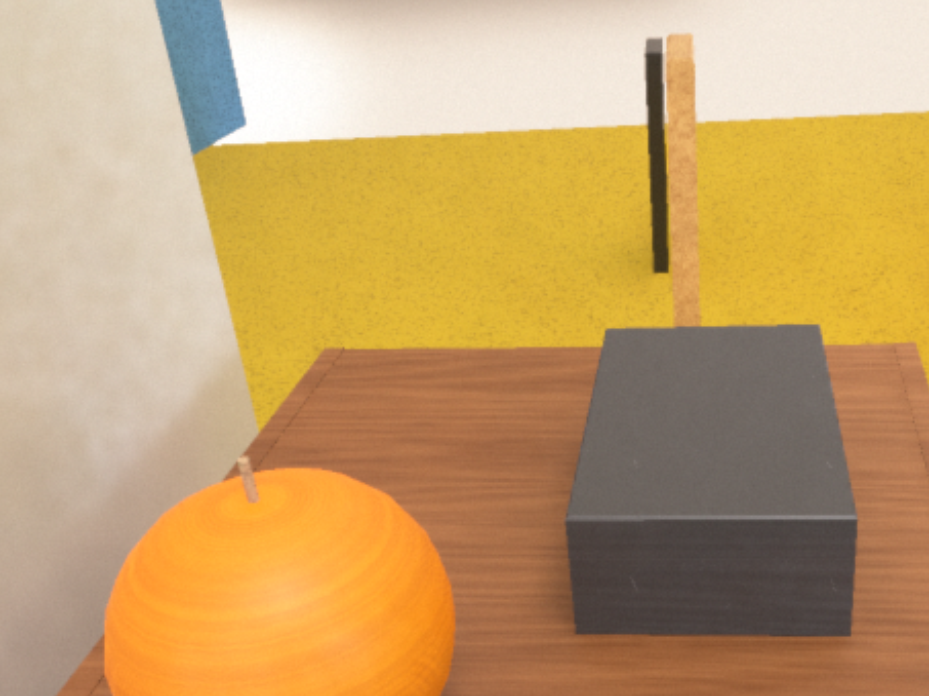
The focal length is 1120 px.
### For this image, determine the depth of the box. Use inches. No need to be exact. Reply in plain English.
About 12 inches.

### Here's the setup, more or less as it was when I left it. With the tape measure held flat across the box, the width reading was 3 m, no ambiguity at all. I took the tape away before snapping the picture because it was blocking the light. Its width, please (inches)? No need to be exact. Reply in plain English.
It looks closer to 3 inches, so I'd double-check that 3 m.

